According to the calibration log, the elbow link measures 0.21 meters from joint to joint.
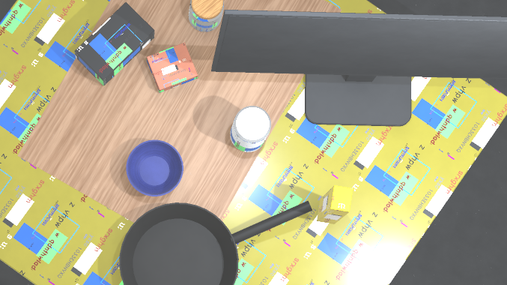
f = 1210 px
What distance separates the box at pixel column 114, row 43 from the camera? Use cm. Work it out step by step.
Actual size ≈ 15.4 cm
Edges: (87, 69), (141, 18)
Size in pixels = √((141 − 87)² + (69 − 18)²) = 74 px
Depth = focal length × actual size ÷ size in pixels = 1210 × 15.4 ÷ 74 = 251.8 cm
